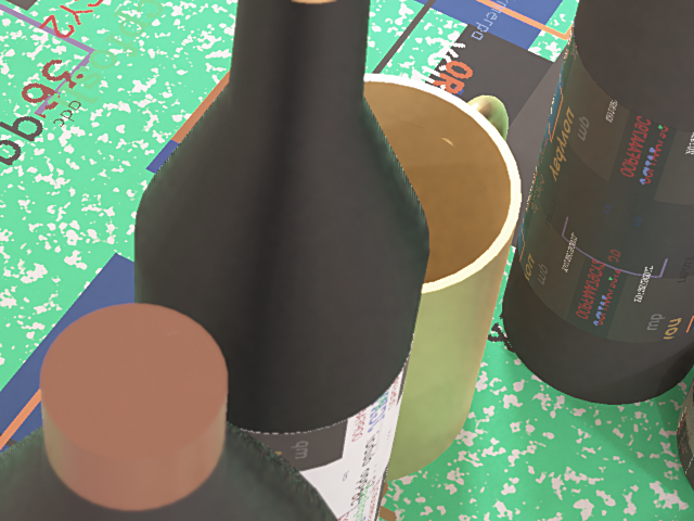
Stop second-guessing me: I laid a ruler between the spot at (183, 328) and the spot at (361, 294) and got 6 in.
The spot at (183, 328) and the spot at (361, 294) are 6 in apart.
